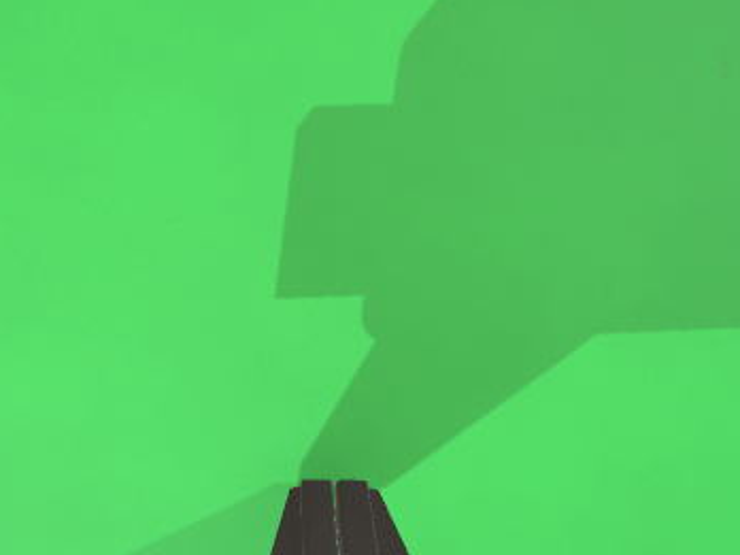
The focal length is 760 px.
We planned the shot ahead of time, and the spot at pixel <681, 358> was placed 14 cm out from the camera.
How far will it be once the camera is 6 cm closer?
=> 8 cm
